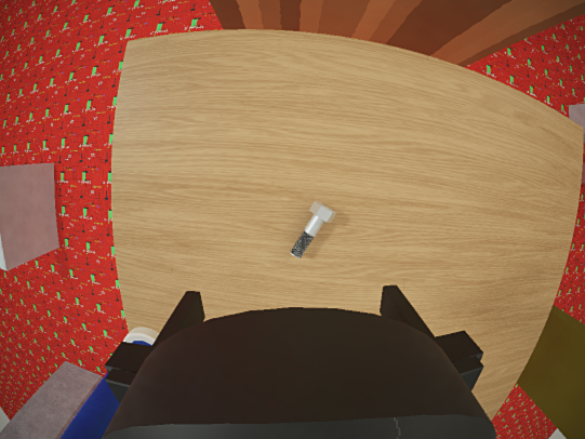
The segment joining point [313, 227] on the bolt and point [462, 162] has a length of 22 cm.
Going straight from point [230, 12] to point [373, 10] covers 38.9 cm.
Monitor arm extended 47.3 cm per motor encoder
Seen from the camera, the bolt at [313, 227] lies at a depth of 29.8 cm.
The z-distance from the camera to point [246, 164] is 30.4 cm.
